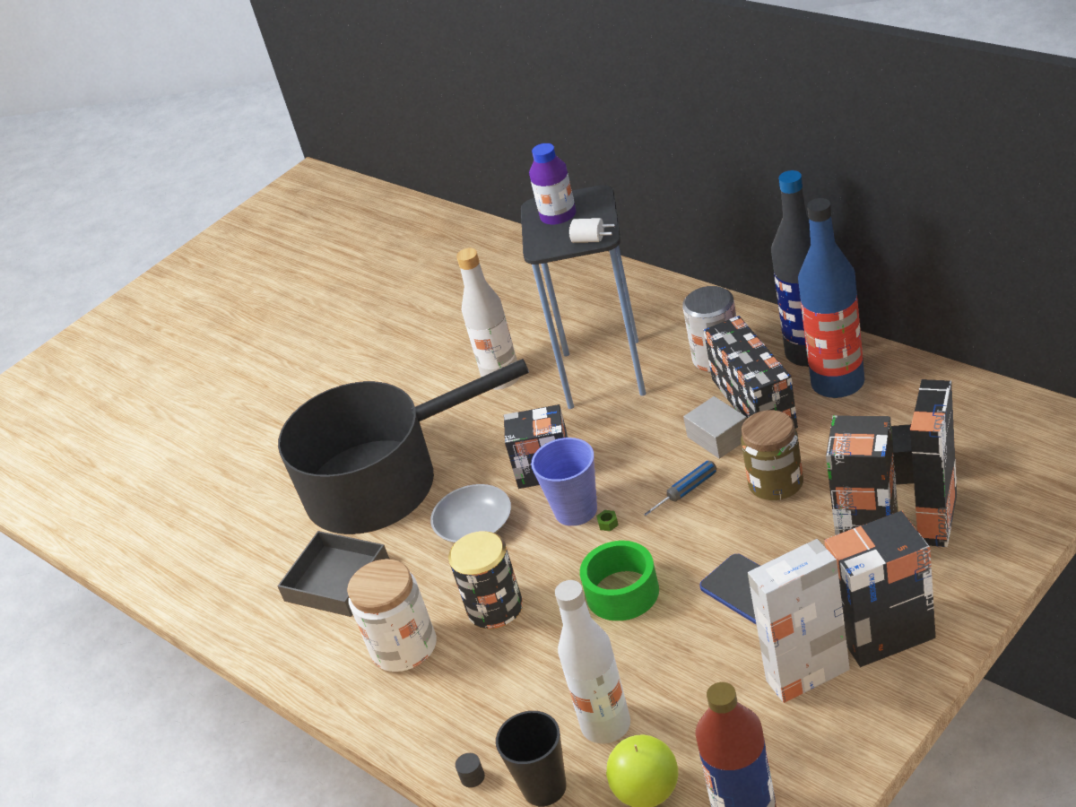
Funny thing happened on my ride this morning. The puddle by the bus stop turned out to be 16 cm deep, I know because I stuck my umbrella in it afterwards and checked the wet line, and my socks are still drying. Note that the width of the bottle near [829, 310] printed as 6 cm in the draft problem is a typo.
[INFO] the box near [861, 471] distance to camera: 184 cm
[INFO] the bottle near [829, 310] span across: 7 cm
